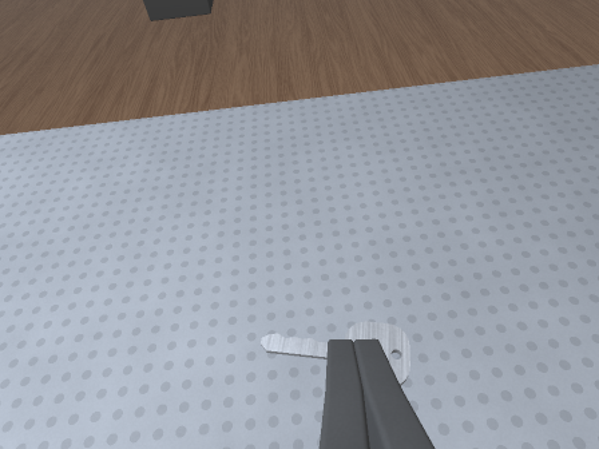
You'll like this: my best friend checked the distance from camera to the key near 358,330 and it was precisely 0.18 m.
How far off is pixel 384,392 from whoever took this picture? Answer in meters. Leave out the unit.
0.12
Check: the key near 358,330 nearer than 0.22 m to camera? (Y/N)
Y
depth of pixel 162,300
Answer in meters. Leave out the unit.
0.21
